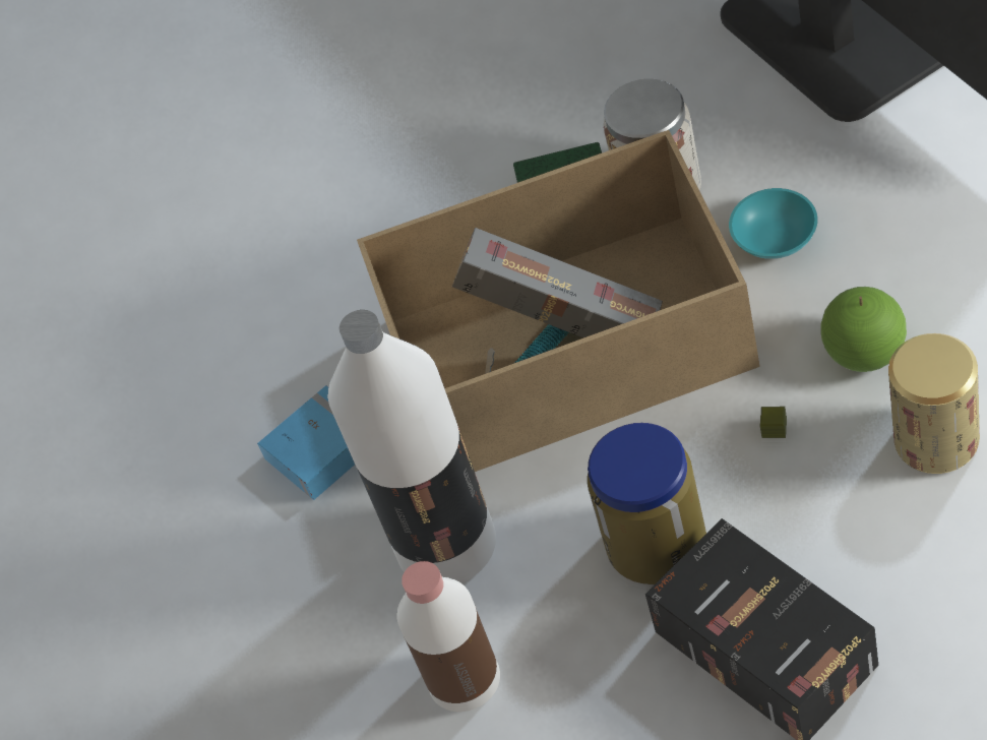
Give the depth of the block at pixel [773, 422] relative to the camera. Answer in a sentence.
The block at pixel [773, 422] has a depth from the camera of 187 cm.

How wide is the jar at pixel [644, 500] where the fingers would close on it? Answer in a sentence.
For the jar at pixel [644, 500], the width is 8 cm.

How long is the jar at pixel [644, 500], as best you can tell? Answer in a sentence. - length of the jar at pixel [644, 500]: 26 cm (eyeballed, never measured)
The true length of the jar at pixel [644, 500], not its pixel size, is 13 cm.

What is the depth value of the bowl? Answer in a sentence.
The distance from the camera to the bowl is 203 cm.

